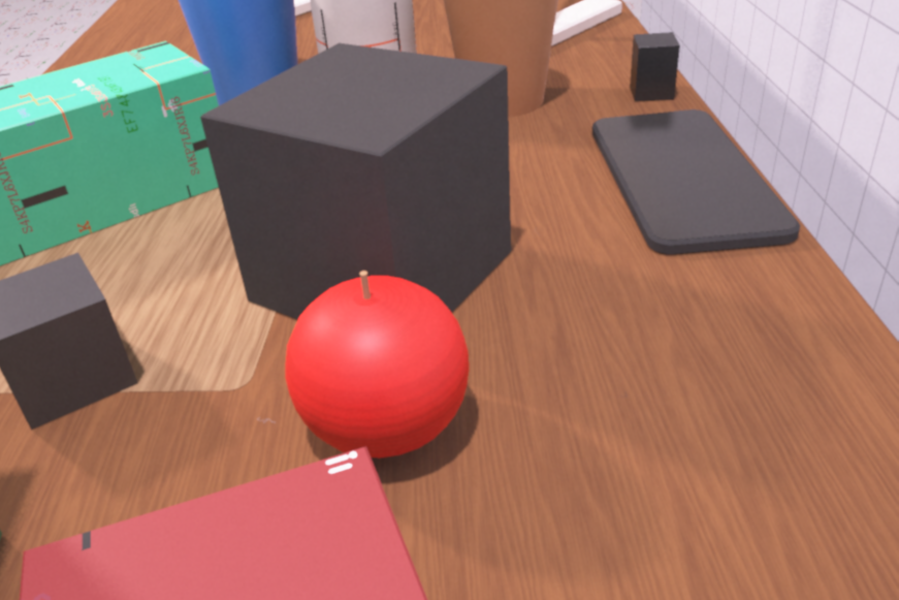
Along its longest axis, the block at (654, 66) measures 4.3 centimeters.
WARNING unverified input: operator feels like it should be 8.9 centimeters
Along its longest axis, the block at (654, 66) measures 4.3 centimeters.
